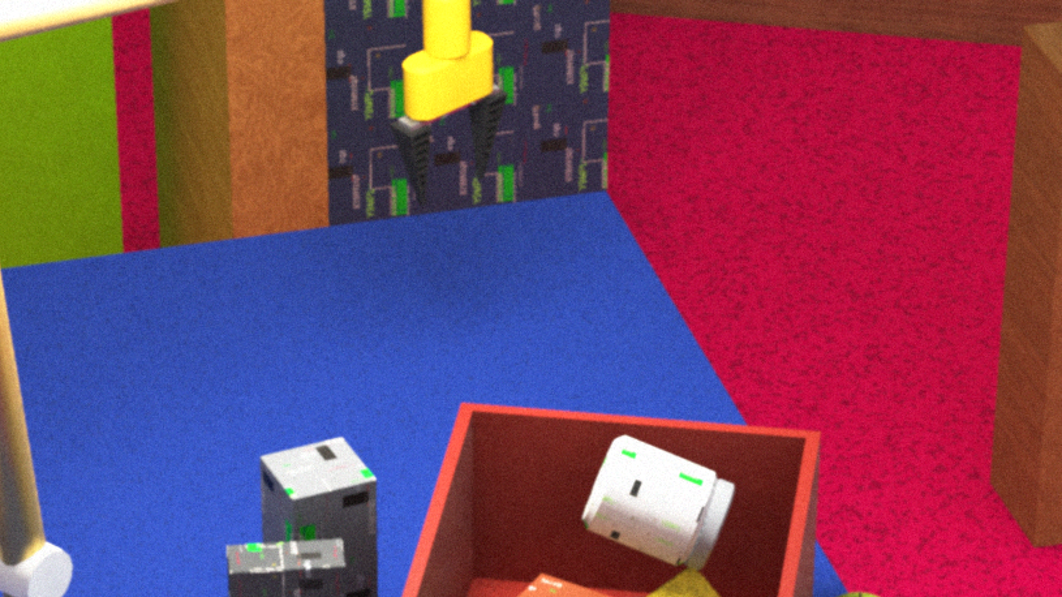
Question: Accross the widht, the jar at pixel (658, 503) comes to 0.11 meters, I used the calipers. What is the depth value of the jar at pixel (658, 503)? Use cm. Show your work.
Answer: True size ~ 11.0 cm (as stated)
Endpoints: (597, 479), (720, 529)
Size in the image = sqrt((720 - 597)**2 + (529 - 479)**2) = 133 px
Focal length ~ 4360 px
Depth = focal length * true size / size in the image = 4360 * 11.0 / 133 = 360.6 cm
